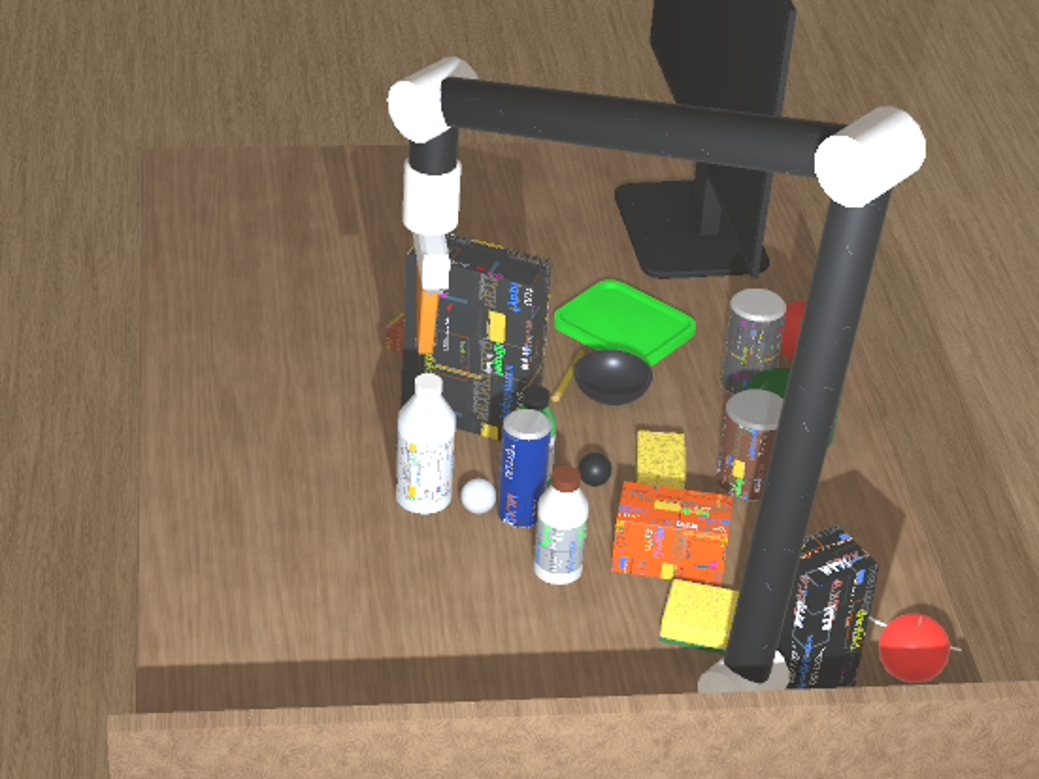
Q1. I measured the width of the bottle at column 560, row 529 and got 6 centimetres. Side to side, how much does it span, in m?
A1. 0.06

